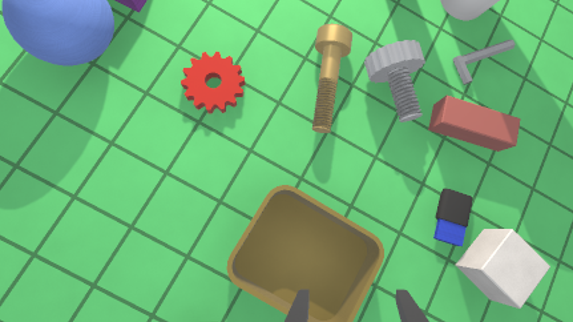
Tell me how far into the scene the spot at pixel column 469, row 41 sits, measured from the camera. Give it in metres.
0.363

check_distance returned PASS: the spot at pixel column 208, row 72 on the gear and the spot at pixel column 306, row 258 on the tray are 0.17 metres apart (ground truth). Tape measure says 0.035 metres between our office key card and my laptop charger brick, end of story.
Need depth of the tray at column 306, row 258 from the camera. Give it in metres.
0.321

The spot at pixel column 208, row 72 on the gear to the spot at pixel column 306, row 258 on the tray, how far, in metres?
0.17

